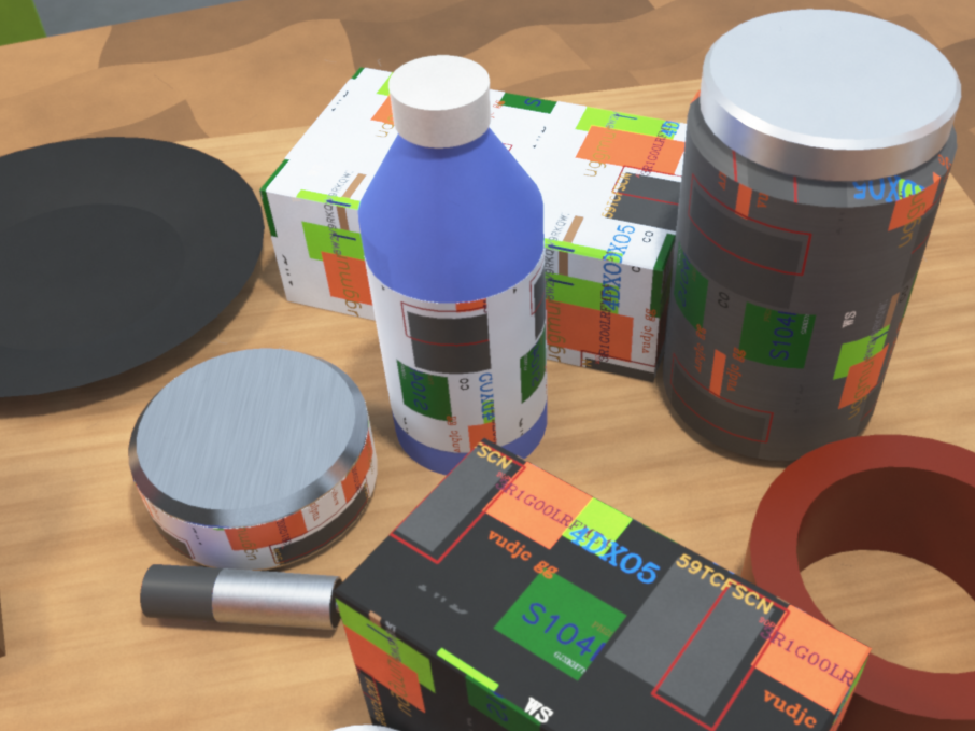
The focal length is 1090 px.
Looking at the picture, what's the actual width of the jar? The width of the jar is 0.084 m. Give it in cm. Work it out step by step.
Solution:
Actual size ≈ 8.4 cm (given)
No estimate is needed, so the answer is 8.4 cm.
